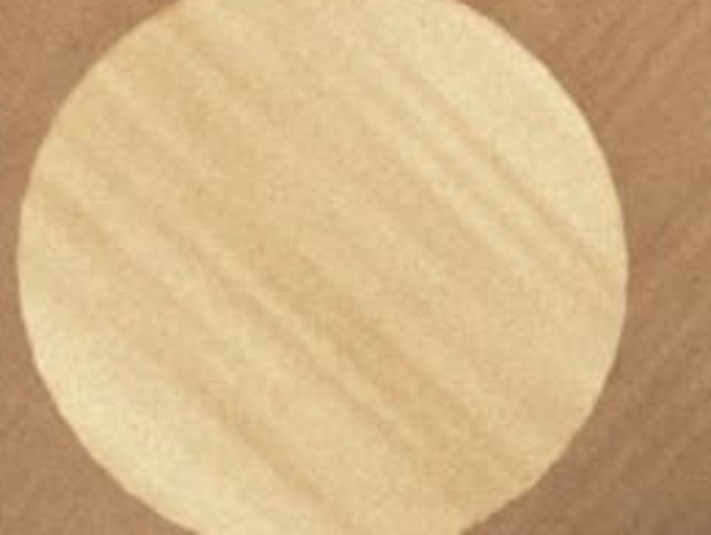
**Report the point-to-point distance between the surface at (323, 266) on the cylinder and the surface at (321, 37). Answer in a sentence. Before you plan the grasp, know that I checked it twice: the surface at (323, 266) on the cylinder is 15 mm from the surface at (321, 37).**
Taking depth into account, the surface at (323, 266) on the cylinder and the surface at (321, 37) are 15 mm apart.

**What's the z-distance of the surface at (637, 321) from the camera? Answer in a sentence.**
The surface at (637, 321) has a depth from the camera of 114 mm.

